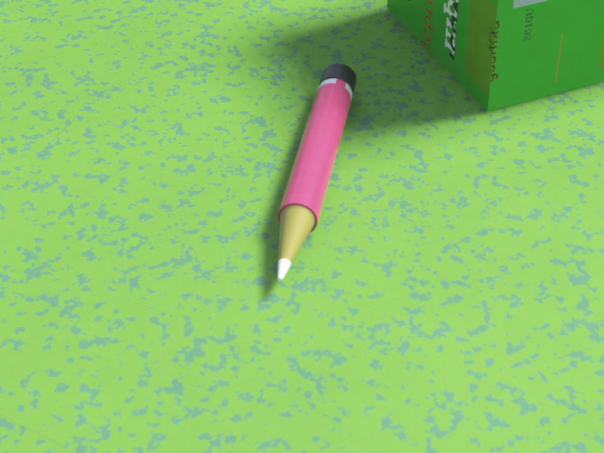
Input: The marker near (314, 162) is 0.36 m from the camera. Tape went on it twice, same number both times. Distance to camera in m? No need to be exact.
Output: That's 0.36 m.
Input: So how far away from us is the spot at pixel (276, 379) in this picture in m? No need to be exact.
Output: 0.31 m.
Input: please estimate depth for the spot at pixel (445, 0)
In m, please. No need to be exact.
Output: The depth is 0.4 m.
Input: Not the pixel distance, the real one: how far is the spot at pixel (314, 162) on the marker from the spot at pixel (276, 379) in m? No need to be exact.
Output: It comes to 0.08 m.
